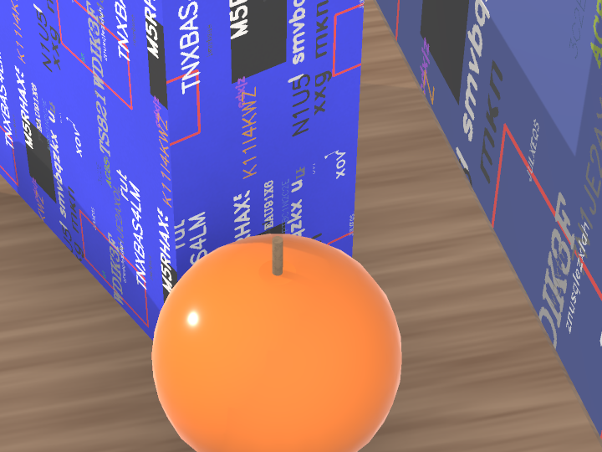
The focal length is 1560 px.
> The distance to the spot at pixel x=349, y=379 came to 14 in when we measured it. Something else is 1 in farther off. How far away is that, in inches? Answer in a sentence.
That comes to 15 in.
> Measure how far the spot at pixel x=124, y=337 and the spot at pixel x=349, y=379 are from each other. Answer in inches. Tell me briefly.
Straight line: 3.6 in.
